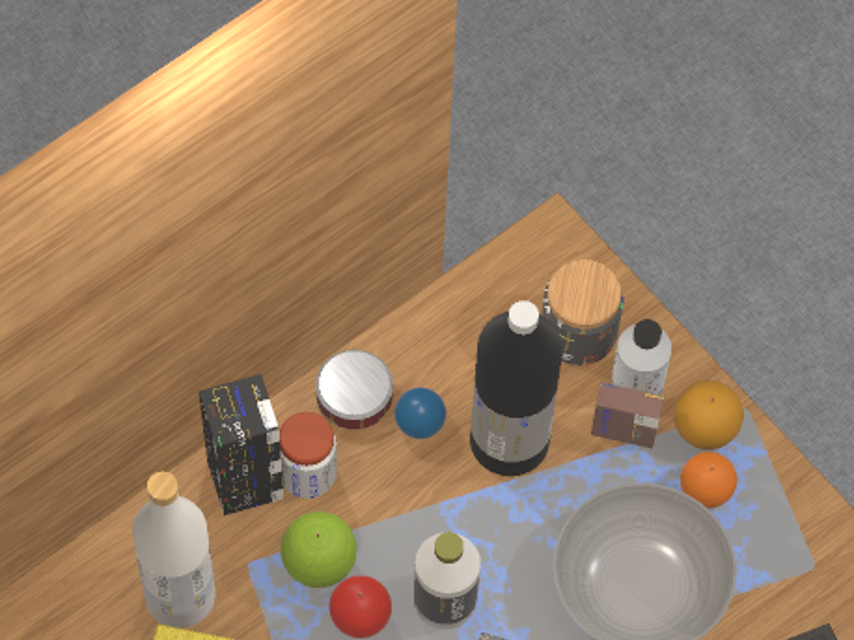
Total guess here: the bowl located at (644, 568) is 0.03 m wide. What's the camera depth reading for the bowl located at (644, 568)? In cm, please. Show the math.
Real size ≈ 19.1 cm
Edges: (583, 506), (708, 632)
Size in pixels = √((708 − 583)² + (632 − 506)²) = 177 px
Focal length ≈ 2910 px
Depth = focal length × real size / size in pixels = 2910 × 19.1 / 177 = 314.0 cm
